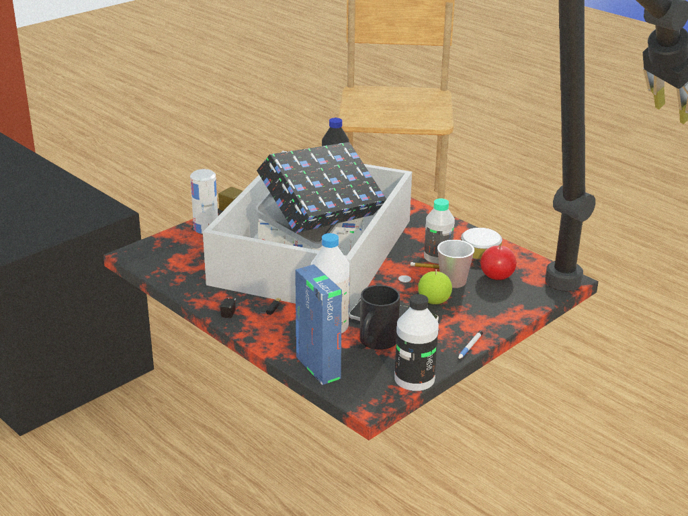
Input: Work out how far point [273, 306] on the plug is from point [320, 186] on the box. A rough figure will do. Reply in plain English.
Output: The straight-line distance between point [273, 306] on the plug and point [320, 186] on the box is 0.3 metres.
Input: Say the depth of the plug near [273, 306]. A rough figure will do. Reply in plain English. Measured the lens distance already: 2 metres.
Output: Seen from the camera, the plug near [273, 306] lies at a depth of 2 metres.
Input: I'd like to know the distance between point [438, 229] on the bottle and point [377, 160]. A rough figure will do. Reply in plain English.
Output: The distance from point [438, 229] on the bottle to point [377, 160] is 2.7 metres.
